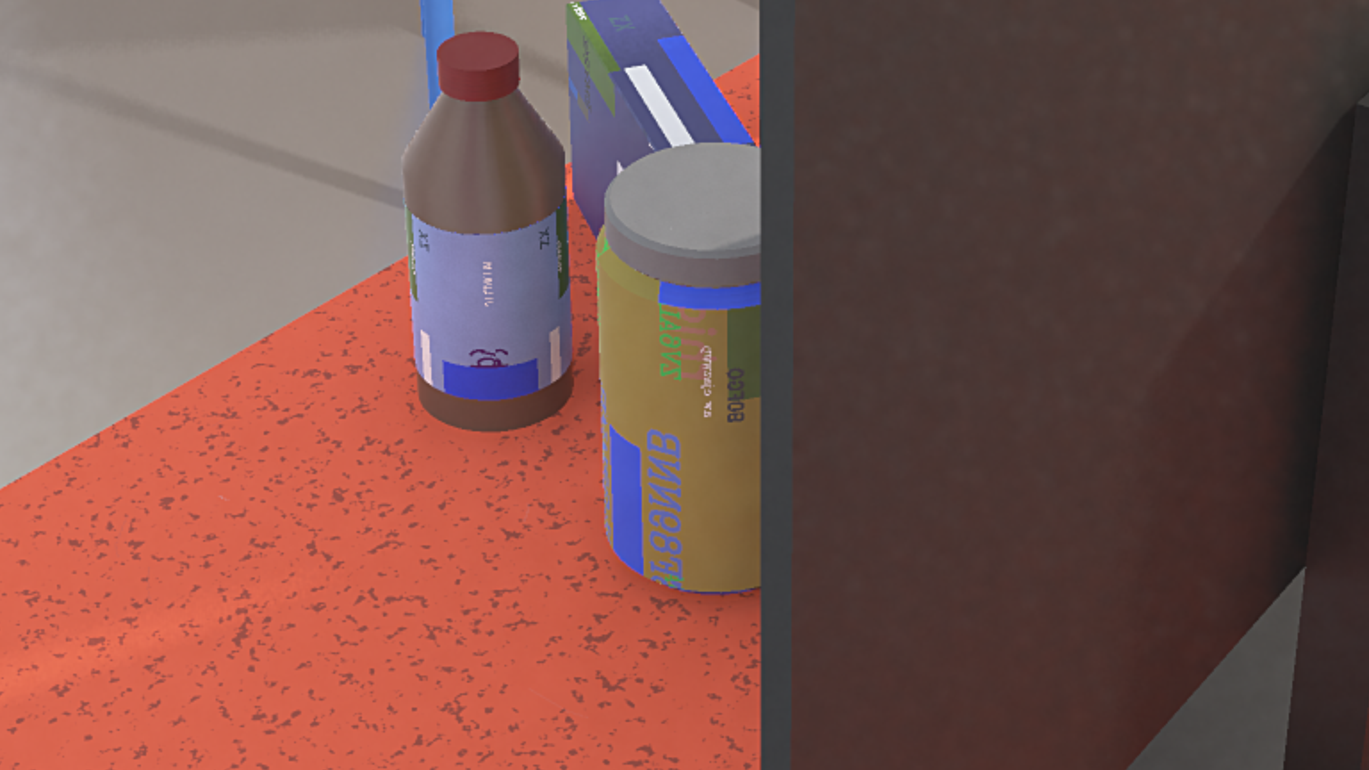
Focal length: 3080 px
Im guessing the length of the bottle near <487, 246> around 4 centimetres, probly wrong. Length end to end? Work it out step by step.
Distance: about 115.2 cm
Edge pixels: (475, 32), (499, 430)
Span in pixels = sqrt((499 - 475)^2 + (430 - 32)^2) = 399 px
True span = distance * span in pixels / focal length = 115.2 * 399 / 3080 = 14.9 cm
